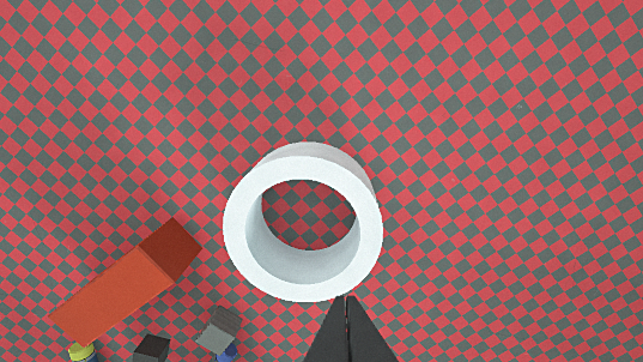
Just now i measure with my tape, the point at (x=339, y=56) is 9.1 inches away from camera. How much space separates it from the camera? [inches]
9.1 inches
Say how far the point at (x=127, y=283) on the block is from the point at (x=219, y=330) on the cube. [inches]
3.3 inches
